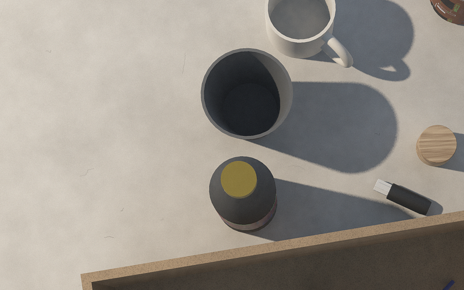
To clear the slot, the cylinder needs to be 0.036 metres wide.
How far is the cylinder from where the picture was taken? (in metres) Around 1.385 metres
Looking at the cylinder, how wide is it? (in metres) Around 0.042 metres
